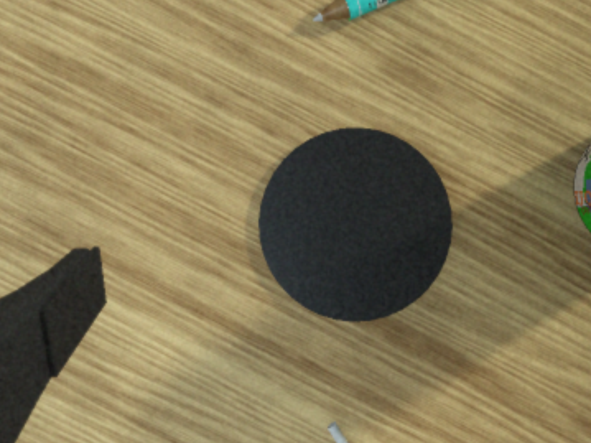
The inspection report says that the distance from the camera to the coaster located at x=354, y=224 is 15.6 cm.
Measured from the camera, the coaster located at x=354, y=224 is 15.6 cm away.
